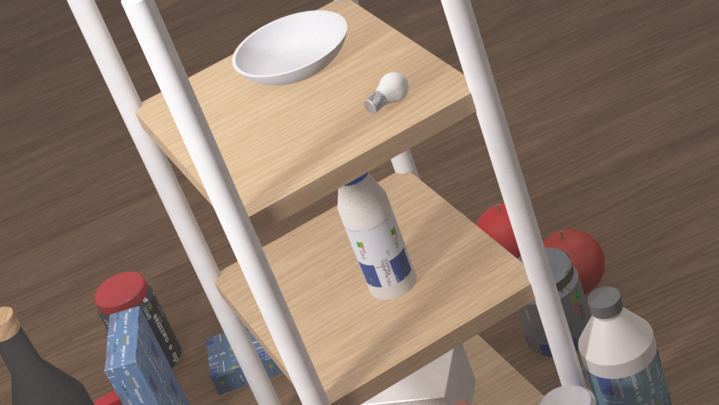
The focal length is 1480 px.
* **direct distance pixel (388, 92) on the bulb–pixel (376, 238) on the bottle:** 16.3cm
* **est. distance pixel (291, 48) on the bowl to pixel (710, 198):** 59cm
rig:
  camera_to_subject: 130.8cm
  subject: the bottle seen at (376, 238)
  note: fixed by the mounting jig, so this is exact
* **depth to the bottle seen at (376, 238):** 130.8cm
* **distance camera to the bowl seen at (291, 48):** 134cm
